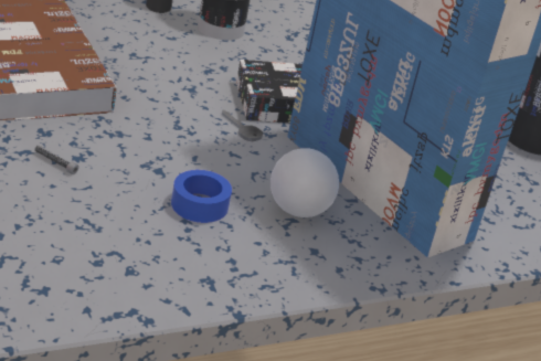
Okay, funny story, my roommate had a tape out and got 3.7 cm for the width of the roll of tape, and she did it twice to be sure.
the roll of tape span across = 3.7 cm
